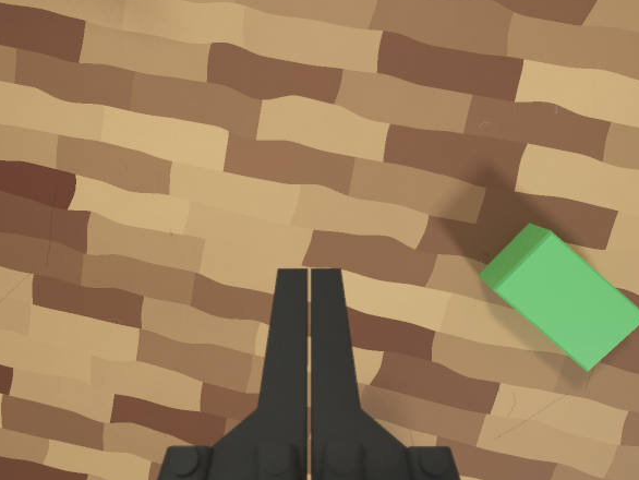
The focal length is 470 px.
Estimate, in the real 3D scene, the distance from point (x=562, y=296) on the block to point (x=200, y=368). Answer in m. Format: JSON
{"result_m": 0.159}

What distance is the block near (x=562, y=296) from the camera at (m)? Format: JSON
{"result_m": 0.179}

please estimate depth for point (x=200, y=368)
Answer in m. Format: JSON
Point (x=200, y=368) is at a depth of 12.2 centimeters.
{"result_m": 0.122}

